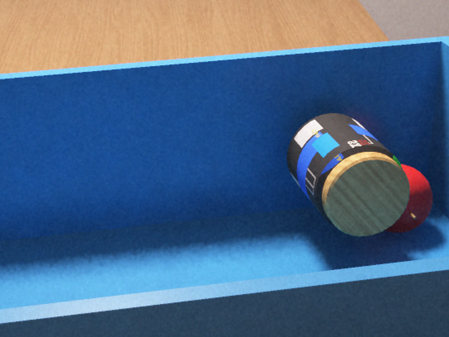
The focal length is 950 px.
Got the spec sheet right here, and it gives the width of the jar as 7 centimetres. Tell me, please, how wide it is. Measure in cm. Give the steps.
Actual span = 7.0 cm (your figure)
No estimate is needed, so the answer is 7.0 cm.
